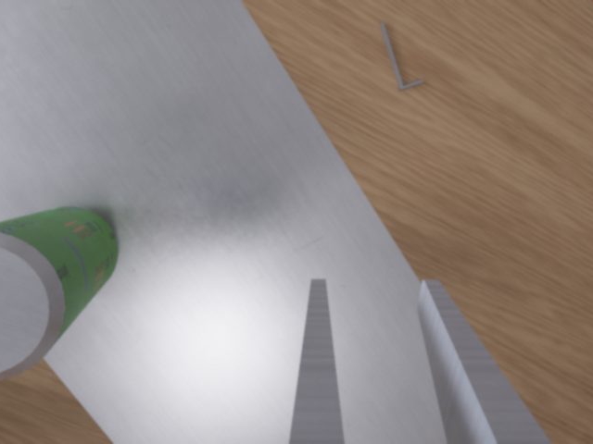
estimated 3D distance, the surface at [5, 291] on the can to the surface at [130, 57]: 0.173 m
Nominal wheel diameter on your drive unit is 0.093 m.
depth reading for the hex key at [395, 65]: 0.329 m
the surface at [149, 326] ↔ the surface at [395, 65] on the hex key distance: 0.221 m
